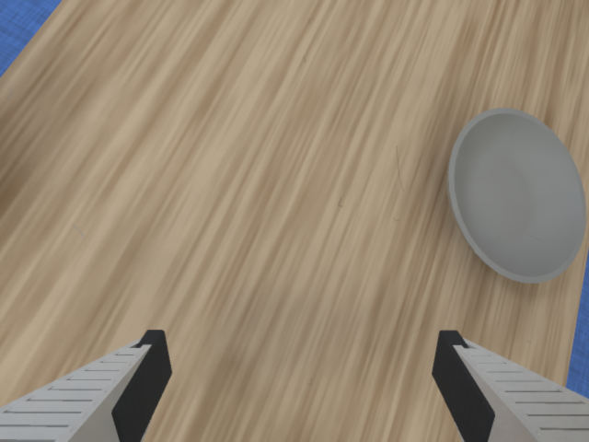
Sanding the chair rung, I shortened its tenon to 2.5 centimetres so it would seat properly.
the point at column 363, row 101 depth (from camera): 15.6 centimetres.
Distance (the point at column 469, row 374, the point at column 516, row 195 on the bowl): 12.9 centimetres.
